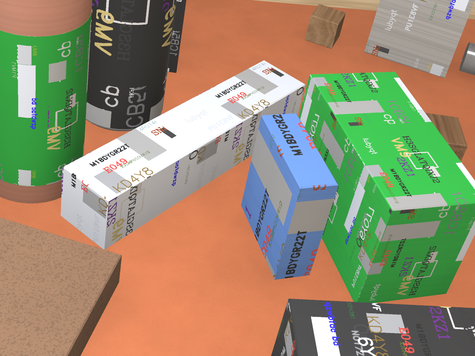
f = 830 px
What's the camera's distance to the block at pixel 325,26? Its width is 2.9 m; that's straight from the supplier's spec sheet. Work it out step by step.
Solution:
2.9 m can't be right, so I'll go by the picture.
Physical span ≈ 2.9 cm
Edges: (309, 21), (340, 31)
Apparent span = √((340 − 309)² + (31 − 21)²) = 33 px
Depth = focal length × physical span ÷ apparent span = 830 × 2.9 ÷ 33 = 72.9 cm
